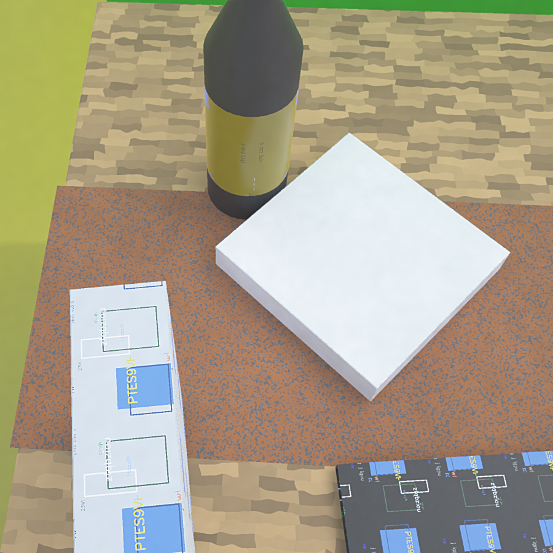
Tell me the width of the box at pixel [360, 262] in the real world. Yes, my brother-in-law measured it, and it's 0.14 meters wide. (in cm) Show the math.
Real size ≈ 14.0 cm (your figure)
Answer: 14.0 cm
